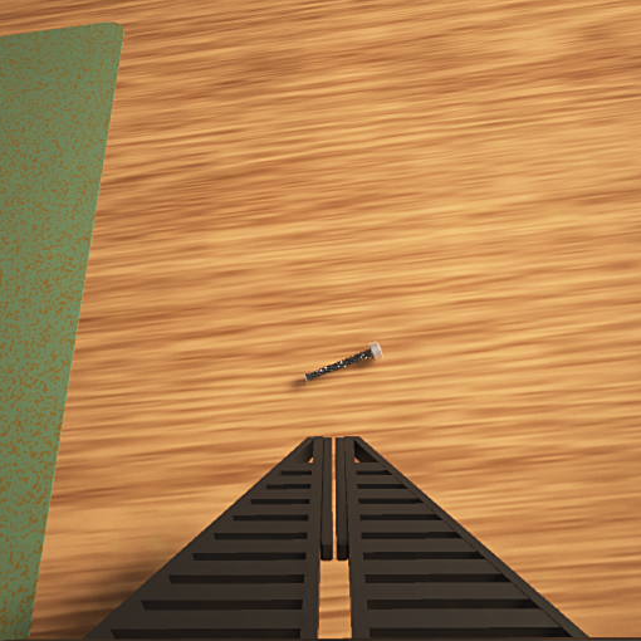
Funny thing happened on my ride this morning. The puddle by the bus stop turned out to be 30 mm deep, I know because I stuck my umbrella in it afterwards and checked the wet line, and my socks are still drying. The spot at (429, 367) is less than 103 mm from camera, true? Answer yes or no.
no
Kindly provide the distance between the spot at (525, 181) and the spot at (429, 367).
108 mm
